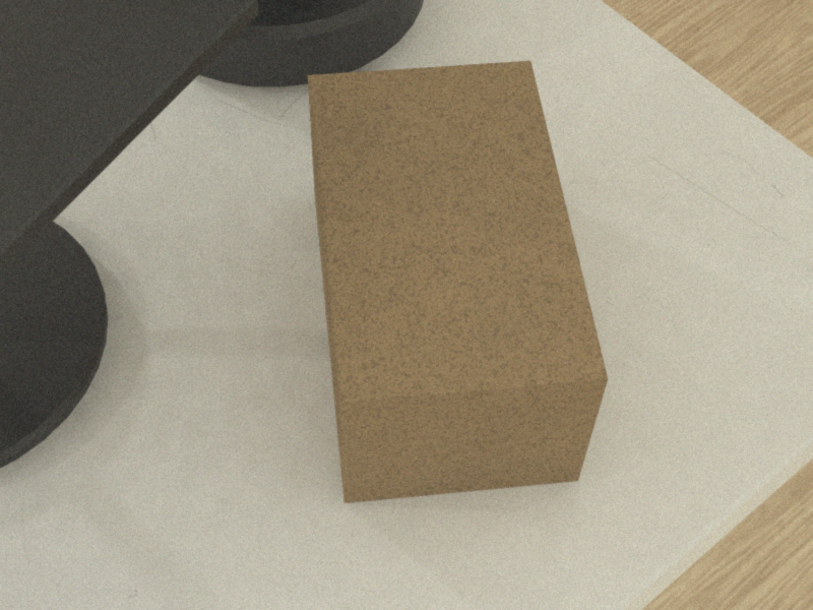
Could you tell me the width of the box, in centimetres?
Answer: 8.3
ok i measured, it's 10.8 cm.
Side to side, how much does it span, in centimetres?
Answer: 10.8
